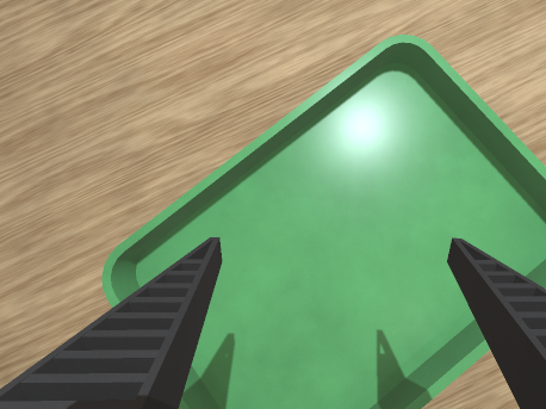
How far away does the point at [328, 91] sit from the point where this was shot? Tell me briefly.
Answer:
268 millimetres from the camera.
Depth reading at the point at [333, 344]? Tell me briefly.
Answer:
287 millimetres.
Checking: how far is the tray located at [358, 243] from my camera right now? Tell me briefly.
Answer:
The depth is 289 millimetres.
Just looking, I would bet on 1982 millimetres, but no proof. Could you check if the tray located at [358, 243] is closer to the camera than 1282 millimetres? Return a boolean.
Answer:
true
